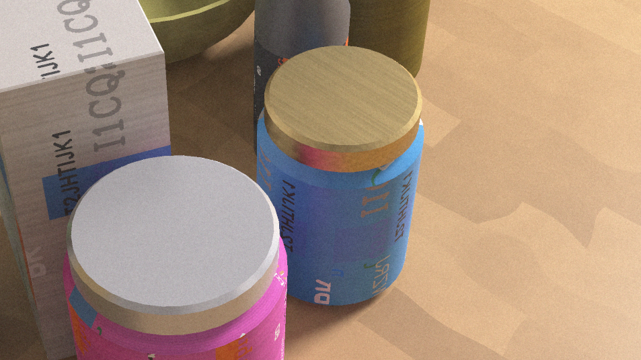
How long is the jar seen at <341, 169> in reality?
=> 0.114 metres.
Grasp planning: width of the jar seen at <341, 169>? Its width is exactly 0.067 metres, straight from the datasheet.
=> 0.067 metres.
